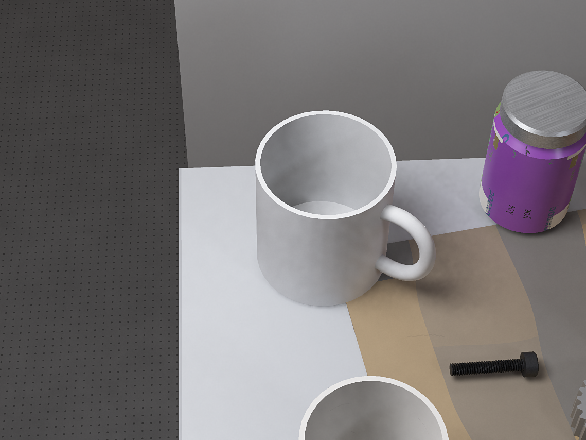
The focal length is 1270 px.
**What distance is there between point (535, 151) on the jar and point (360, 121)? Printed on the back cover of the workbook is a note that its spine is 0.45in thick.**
About 4.3in.

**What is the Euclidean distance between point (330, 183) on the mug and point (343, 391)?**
My estimate is 7.7in.

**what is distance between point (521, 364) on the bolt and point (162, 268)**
The distance is about 36.2in.

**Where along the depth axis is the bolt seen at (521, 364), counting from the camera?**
Approximately 30.4in.

